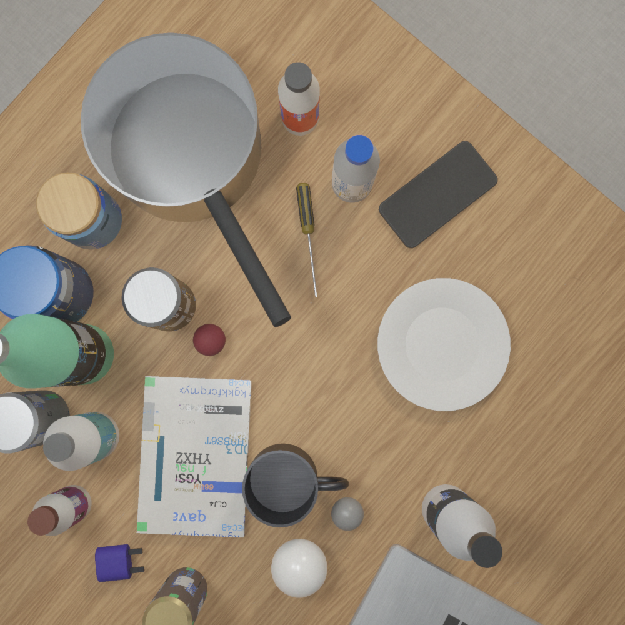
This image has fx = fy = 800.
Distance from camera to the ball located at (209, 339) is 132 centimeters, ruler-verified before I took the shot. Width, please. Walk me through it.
Distance = 132.0 cm (from the question)
Edge pixels: (193, 340), (225, 340)
Apparent size = 225 − 193 = 32 px
True size = distance × apparent size / focal length = 132.0 × 32 / 800 = 5.3 cm
